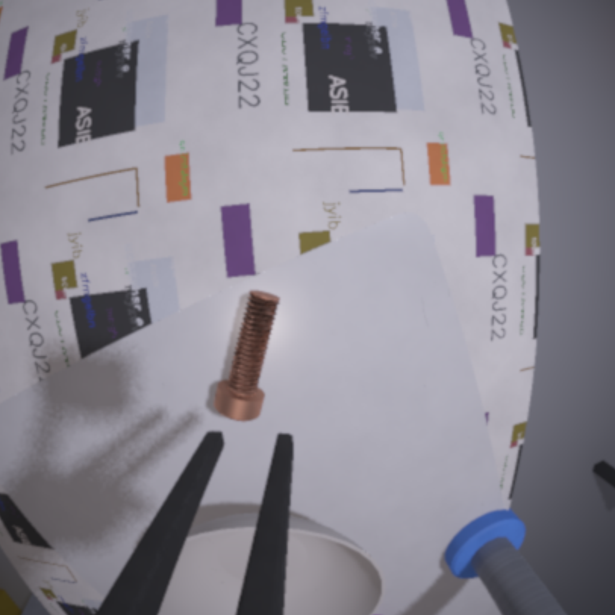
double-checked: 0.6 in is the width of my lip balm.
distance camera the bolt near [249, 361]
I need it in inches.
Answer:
9
